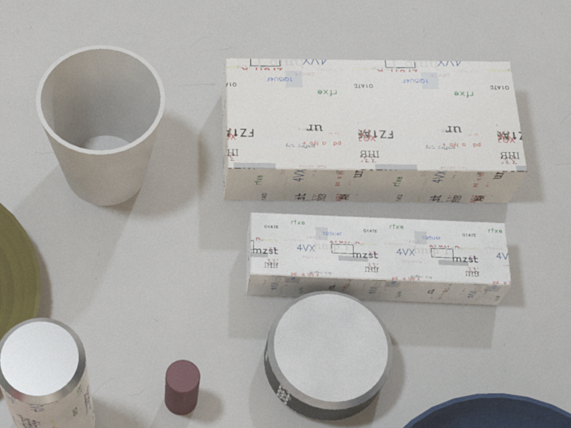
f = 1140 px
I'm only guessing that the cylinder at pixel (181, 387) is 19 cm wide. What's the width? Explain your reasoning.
Distance ≈ 73.6 cm
Edges: (164, 386), (198, 388)
Apparent size = √((198 − 164)² + (388 − 386)²) = 34 px
Real size = distance × apparent size ÷ focal length = 73.6 × 34 ÷ 1140 = 2.2 cm
